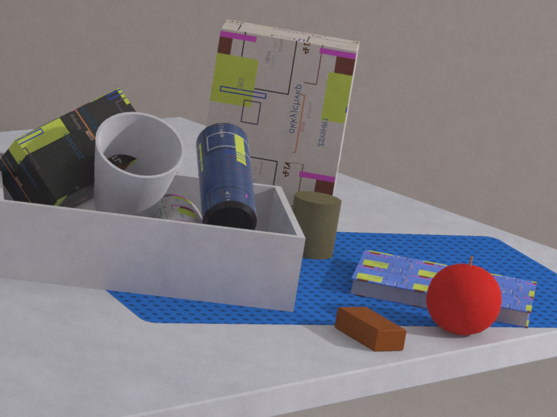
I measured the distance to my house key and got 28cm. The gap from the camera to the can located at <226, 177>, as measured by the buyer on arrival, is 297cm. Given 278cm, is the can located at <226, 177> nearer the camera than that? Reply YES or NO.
NO
